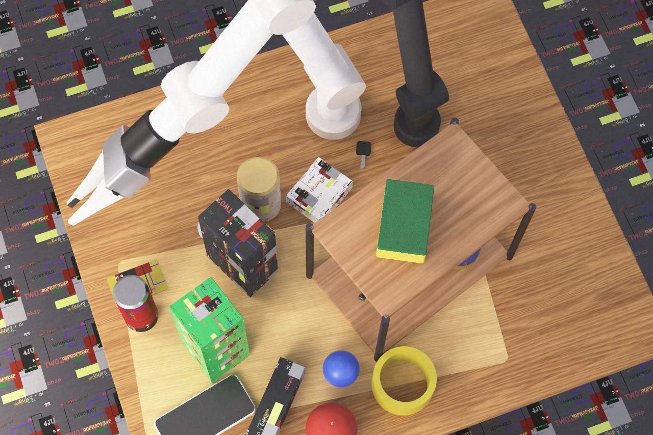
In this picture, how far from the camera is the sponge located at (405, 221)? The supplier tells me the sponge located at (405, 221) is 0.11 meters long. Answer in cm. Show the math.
Physical size ≈ 11.0 cm (from the question)
Edge pixels: (400, 259), (410, 182)
Size in pixels = √((410 − 400)² + (259 − 182)²) = 78 px
Focal length ≈ 1240 px
Depth = focal length × physical size / size in pixels = 1240 × 11.0 / 78 = 174.9 cm
